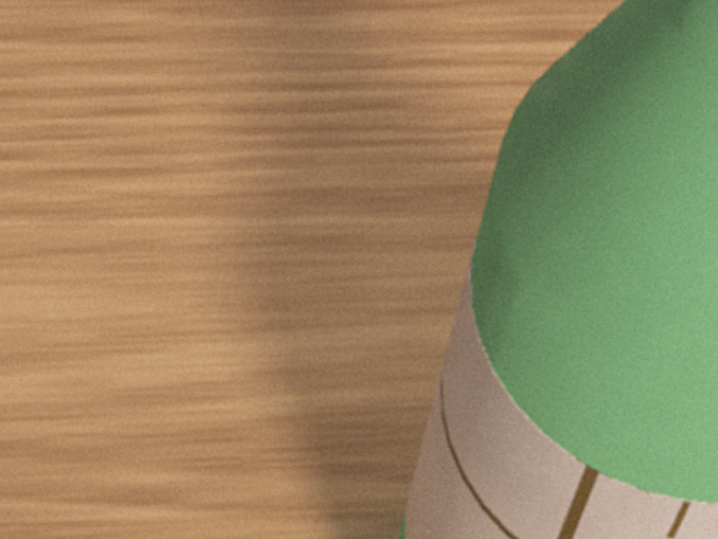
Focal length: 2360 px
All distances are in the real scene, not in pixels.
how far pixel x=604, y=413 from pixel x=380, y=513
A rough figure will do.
14 cm
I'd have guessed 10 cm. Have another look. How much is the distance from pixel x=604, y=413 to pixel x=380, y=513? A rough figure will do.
14 cm
